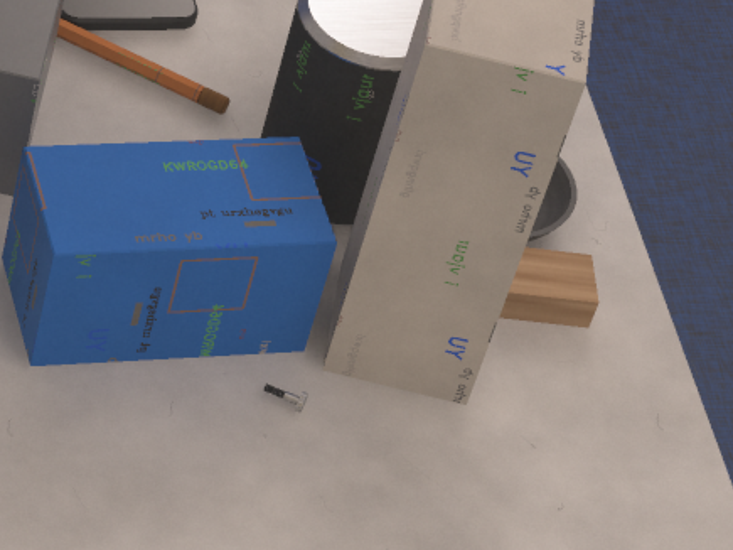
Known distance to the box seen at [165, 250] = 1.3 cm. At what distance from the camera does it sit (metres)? It looks closer to 1.33 metres, so I'd double-check that 1.3 cm.
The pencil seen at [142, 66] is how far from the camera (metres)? 1.51 metres.
